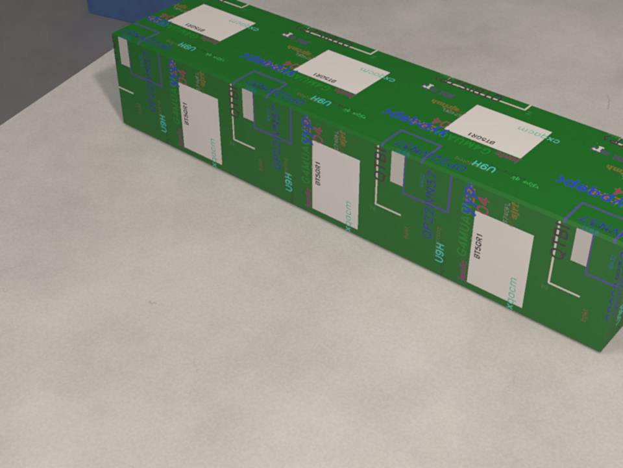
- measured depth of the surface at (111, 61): 39.2 cm
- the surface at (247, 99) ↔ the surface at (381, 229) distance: 5.8 cm
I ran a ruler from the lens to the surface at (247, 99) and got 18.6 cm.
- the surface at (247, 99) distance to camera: 18.6 cm
